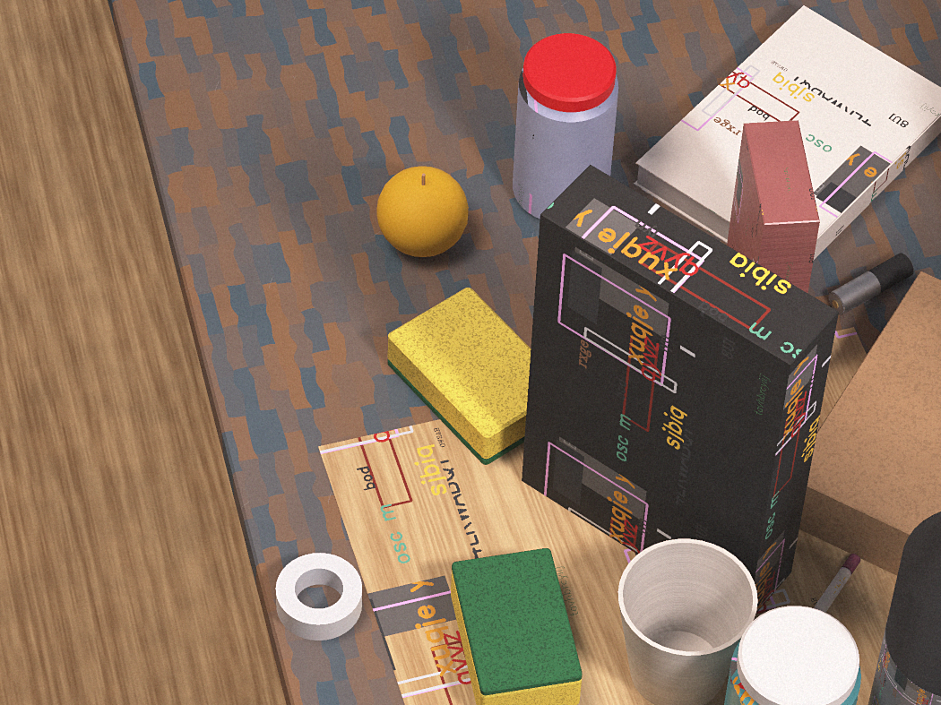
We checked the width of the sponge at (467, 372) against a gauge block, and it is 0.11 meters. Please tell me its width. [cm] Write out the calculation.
True size = 11.0 cm (your figure)
So the width is 11.0 cm.
